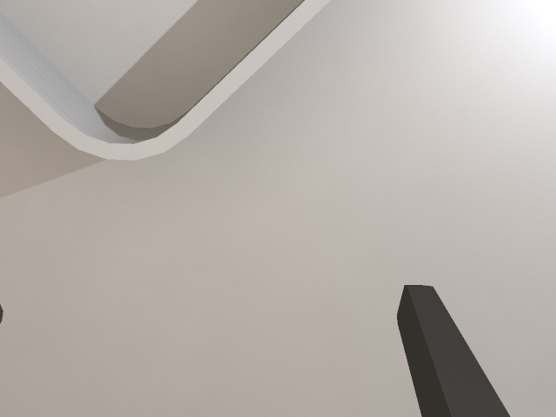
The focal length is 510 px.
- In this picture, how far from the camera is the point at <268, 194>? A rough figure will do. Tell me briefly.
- Looks like 17 cm.
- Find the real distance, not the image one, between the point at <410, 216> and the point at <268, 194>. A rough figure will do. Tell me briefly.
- Roughly 5 cm.
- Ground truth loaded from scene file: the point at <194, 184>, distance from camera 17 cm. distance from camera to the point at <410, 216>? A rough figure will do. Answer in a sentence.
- That's 18 cm.
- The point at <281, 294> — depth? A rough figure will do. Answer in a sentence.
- It's 18 cm away.
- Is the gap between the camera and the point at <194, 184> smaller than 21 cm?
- yes
